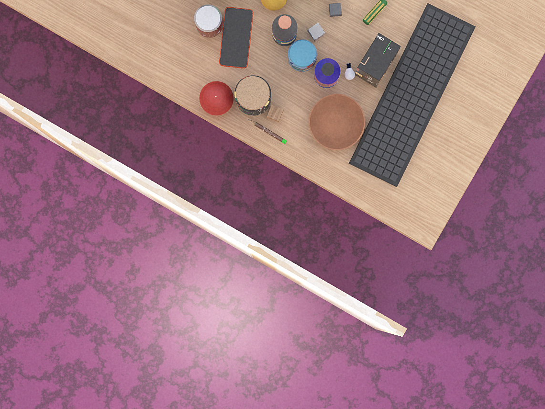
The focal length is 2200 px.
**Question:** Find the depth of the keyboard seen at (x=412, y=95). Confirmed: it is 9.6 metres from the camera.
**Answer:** 9.6 metres

